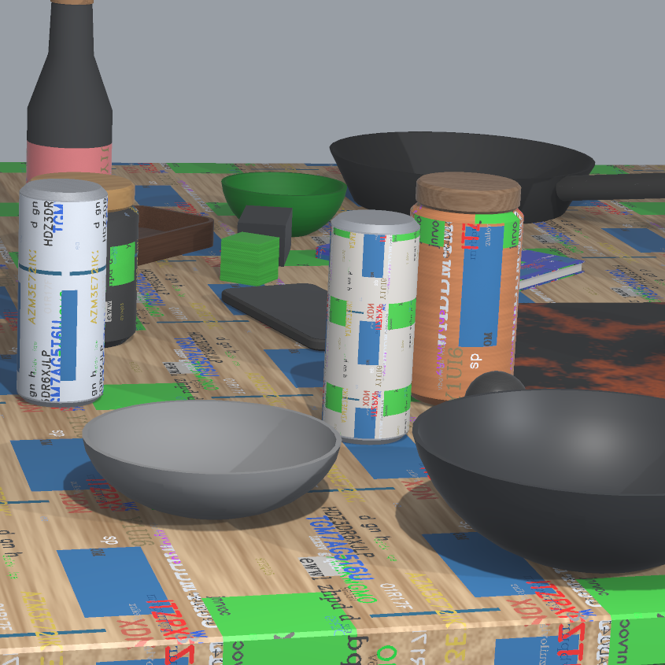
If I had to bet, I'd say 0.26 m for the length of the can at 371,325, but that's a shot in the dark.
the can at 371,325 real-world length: 0.14 m
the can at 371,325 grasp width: 0.05 m
